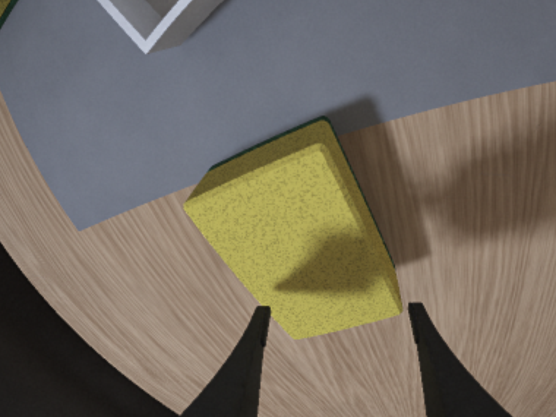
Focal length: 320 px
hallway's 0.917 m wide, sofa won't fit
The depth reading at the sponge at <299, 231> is 0.124 m.
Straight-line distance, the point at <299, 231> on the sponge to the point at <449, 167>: 0.081 m.
